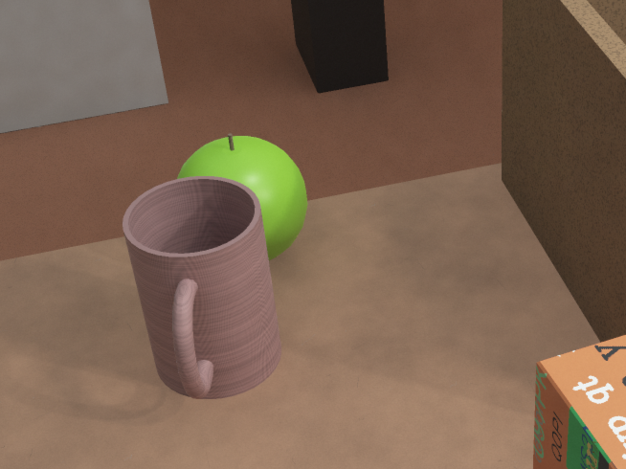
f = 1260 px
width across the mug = 69 millimeters
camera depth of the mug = 637 millimeters
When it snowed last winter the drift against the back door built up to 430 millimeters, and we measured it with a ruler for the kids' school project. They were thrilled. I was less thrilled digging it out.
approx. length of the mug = 120 millimeters
